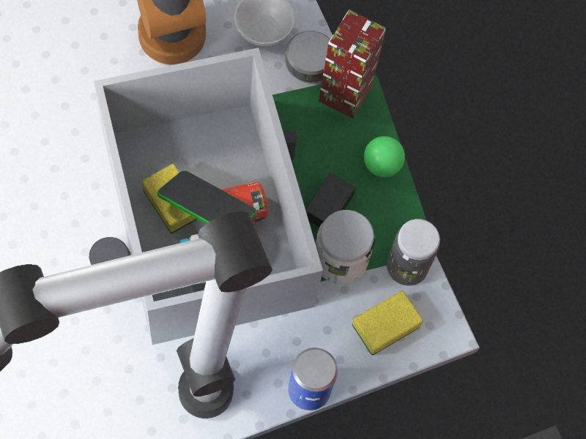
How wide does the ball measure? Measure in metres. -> Roughly 0.06 m
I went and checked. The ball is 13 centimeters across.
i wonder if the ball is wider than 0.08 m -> Yes
